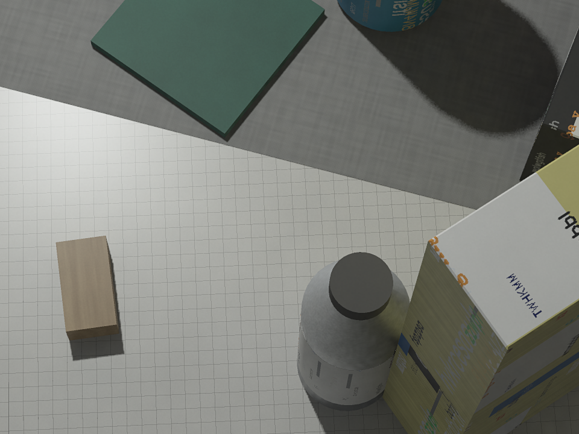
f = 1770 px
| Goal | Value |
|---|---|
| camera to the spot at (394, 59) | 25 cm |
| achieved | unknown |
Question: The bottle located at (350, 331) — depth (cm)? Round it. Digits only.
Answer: 85

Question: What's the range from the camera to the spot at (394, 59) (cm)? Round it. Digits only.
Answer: 104

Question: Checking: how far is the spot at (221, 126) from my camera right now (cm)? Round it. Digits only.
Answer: 102

